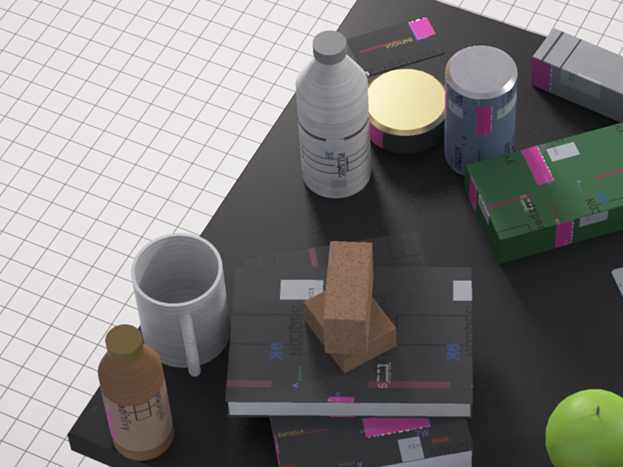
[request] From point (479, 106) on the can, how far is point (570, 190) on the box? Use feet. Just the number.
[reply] 0.4
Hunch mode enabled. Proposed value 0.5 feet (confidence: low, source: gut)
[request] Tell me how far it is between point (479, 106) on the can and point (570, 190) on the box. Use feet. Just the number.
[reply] 0.4
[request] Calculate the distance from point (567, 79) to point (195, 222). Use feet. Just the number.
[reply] 3.3
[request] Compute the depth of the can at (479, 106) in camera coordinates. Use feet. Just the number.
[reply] 6.1
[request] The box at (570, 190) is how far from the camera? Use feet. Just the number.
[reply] 6.2
